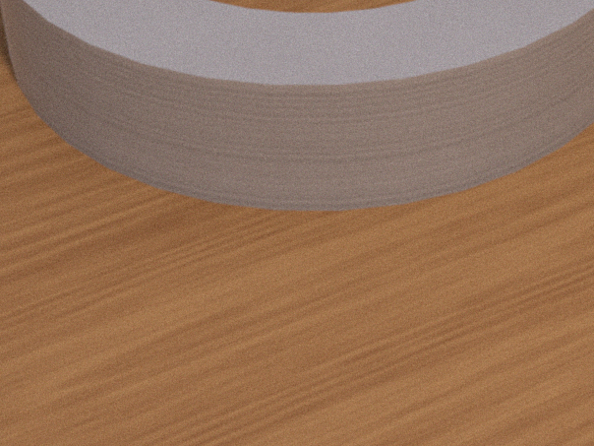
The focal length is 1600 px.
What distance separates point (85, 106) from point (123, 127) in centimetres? 0.8cm.
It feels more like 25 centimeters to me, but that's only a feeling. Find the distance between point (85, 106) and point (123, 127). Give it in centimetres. 0.8cm.
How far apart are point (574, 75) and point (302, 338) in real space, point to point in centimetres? 6.3cm.
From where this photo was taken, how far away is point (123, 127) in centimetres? 25.1cm.
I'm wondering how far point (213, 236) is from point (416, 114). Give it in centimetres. 3.6cm.
